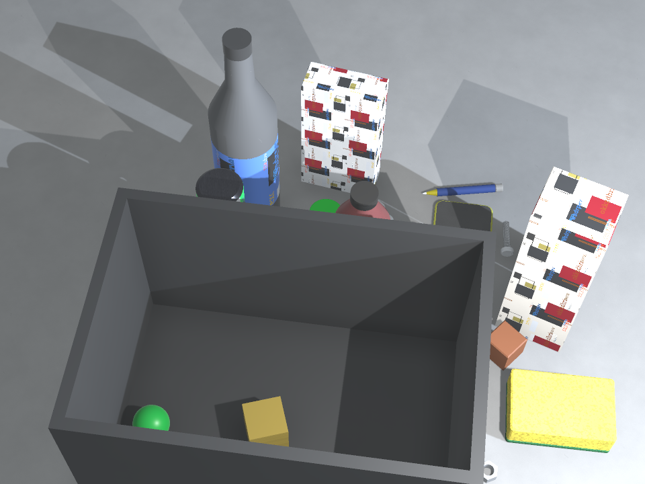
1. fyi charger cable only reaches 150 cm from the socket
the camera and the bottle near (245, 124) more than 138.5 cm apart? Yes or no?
no
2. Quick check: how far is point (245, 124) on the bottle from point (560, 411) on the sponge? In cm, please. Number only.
45.8
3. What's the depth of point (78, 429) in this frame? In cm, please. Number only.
91.7
